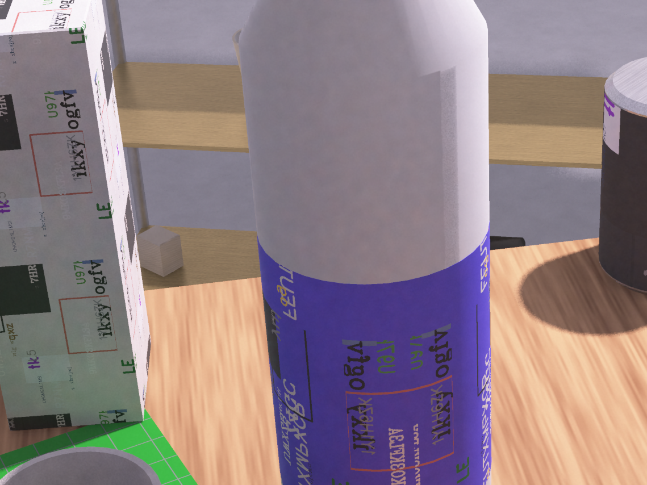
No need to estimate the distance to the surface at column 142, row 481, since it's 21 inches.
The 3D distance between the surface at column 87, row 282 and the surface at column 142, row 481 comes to 5.6 inches.
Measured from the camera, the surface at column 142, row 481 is 21 inches away.
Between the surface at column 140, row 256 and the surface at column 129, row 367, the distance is 47.9 inches.
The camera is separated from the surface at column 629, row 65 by 29.4 inches.
